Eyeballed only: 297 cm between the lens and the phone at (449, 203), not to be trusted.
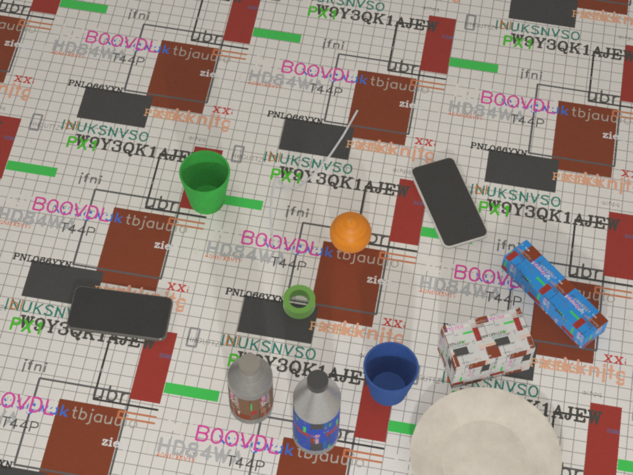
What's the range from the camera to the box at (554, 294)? 240 cm
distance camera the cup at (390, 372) 237 cm
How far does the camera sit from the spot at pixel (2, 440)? 230 cm
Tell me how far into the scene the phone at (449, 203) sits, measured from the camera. 251 cm
